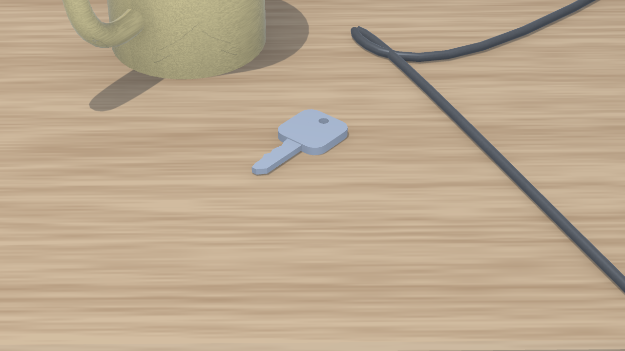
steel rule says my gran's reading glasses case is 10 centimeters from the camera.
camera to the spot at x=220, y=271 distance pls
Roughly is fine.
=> The spot at x=220, y=271 has a depth from the camera of 46 centimeters.
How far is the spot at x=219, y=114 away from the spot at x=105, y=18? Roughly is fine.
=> A string stretched from the spot at x=219, y=114 to the spot at x=105, y=18 would measure 10 centimeters.
